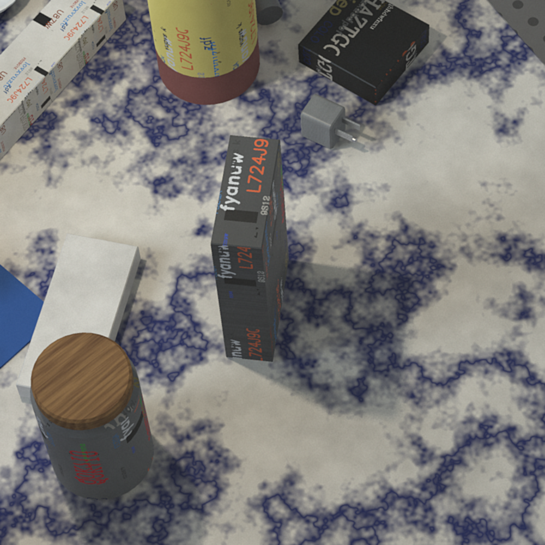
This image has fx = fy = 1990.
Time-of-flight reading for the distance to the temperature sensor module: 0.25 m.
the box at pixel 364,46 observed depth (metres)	1.68
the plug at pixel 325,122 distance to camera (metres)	1.64
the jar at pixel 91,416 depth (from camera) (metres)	1.4
